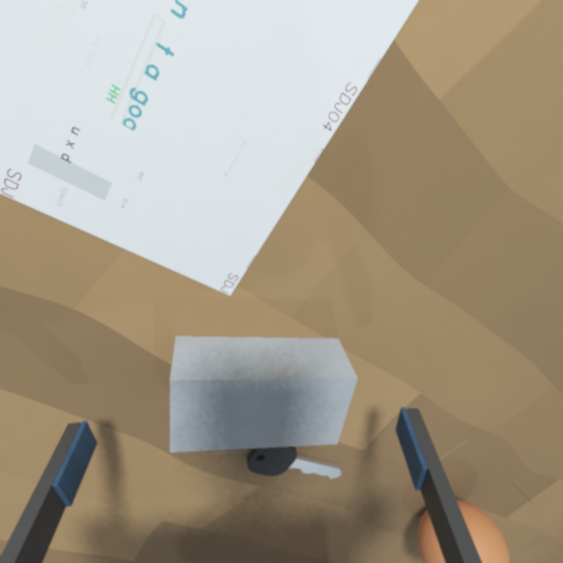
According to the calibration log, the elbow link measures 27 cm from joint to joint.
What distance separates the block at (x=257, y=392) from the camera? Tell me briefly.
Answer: In camera coordinates, the block at (x=257, y=392) has a depth of 10.9 cm.
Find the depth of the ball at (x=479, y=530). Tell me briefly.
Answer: Measured from the camera, the ball at (x=479, y=530) is 16.8 cm away.
